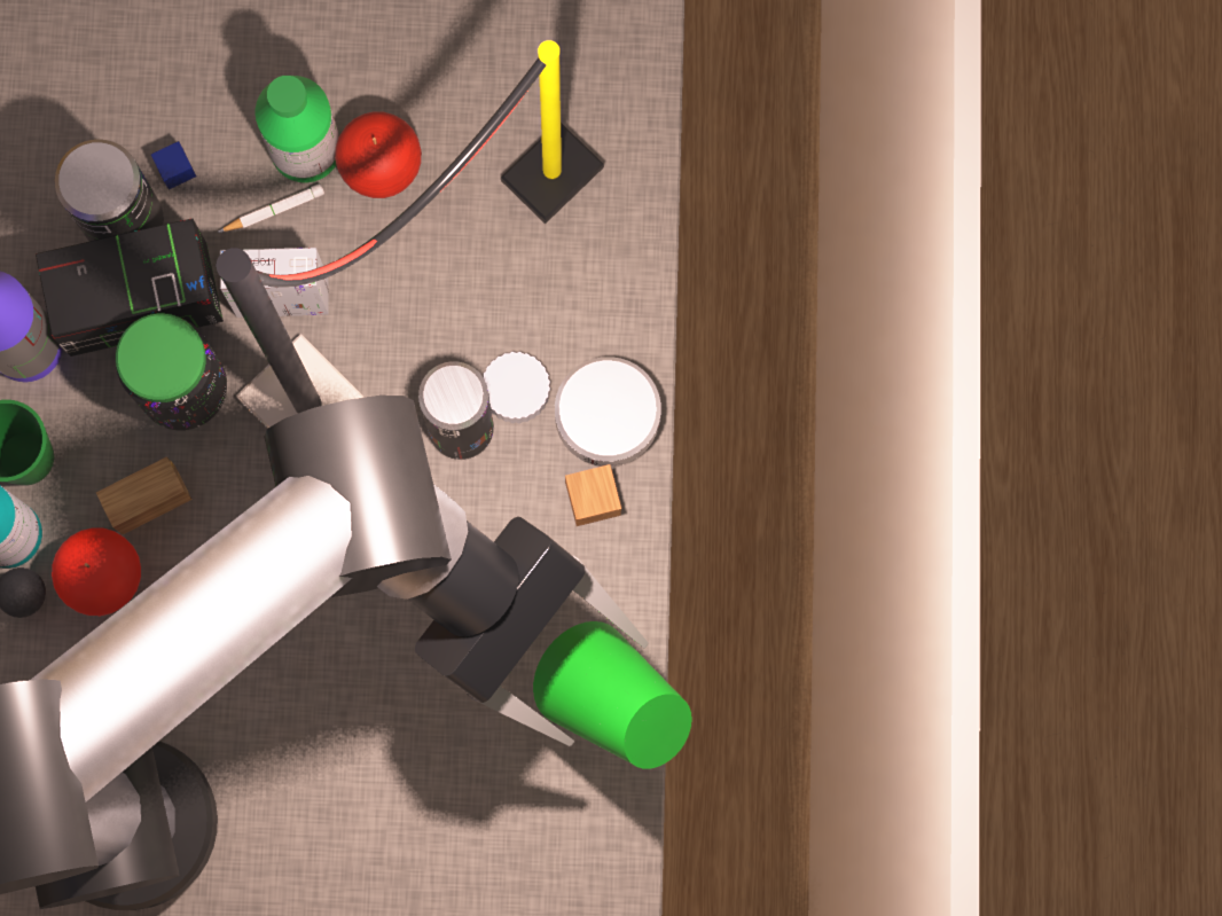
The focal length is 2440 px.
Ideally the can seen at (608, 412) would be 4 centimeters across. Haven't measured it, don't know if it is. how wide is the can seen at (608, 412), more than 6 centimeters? yes
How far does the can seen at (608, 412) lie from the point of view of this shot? 194 centimeters
